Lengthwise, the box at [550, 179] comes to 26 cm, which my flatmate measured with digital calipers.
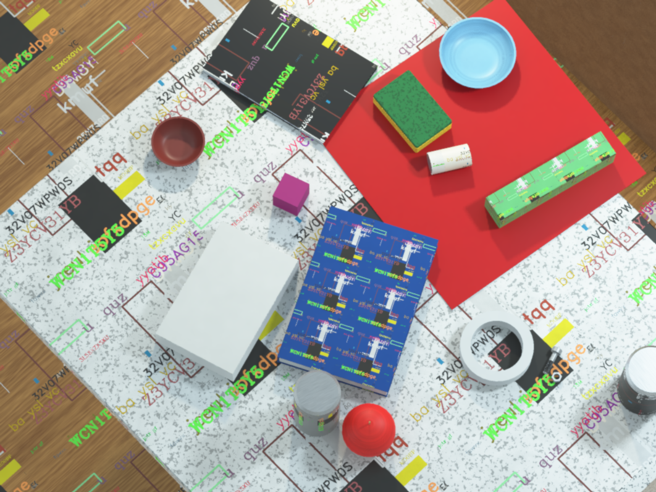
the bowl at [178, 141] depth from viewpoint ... 487 cm
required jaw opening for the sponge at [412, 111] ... 9 cm
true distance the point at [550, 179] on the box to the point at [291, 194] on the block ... 48 cm
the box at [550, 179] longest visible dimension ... 26 cm
